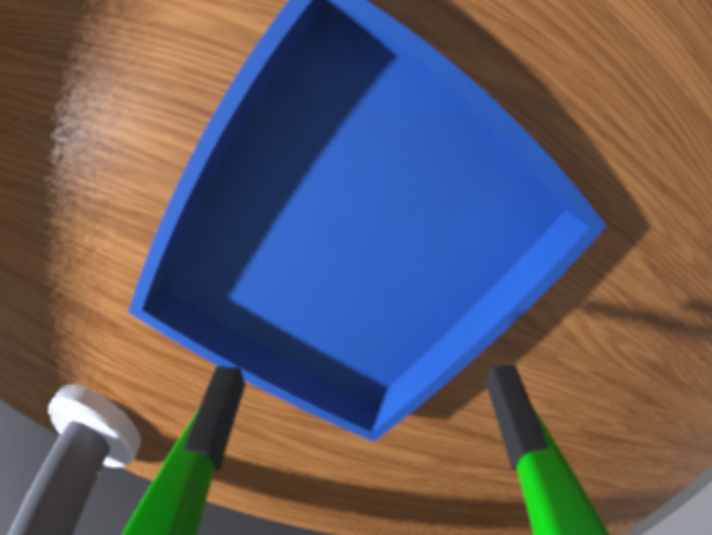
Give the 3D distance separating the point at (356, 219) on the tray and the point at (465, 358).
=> 8.7 centimeters
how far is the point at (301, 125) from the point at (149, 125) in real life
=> 7.6 centimeters
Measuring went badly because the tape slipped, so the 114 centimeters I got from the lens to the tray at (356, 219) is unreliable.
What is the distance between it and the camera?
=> 16.9 centimeters
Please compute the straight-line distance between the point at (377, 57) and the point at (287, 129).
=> 4.9 centimeters
